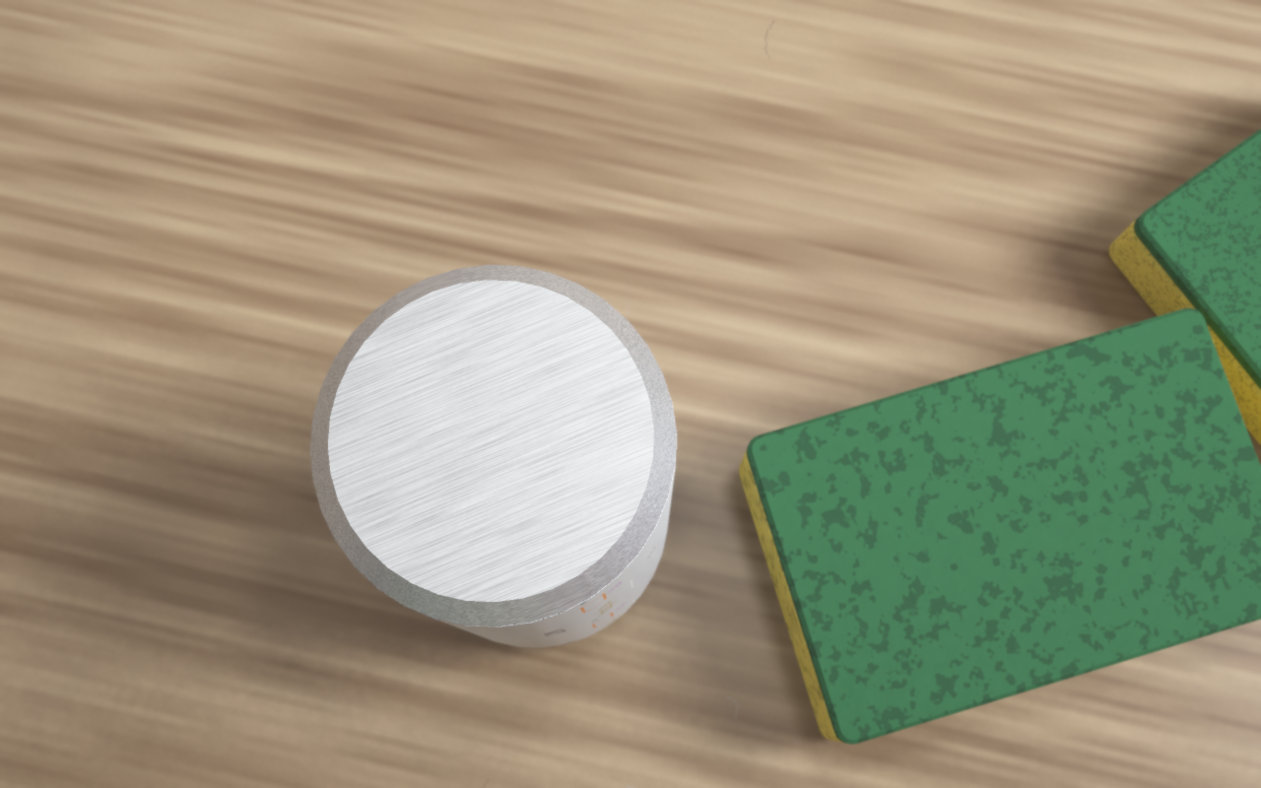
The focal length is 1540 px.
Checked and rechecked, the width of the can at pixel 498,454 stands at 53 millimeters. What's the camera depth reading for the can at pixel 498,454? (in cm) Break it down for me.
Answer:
Actual span = 5.3 cm (from the question)
Edge pixels: (324, 381), (668, 513)
Span in the image = √((668 − 324)² + (513 − 381)²) = 368 px
Depth = focal length × actual span / span in the image = 1540 × 5.3 / 368 = 22.2 cm
